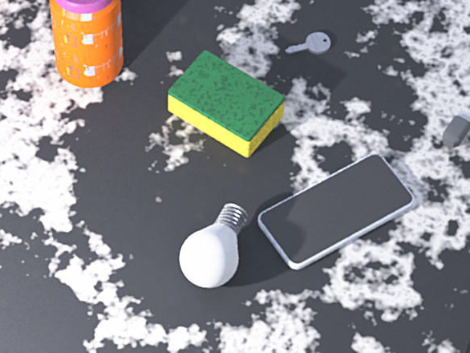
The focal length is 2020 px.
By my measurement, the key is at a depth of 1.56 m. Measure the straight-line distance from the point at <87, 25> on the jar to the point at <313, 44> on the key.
approx. 0.19 m
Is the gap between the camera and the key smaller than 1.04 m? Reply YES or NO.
NO
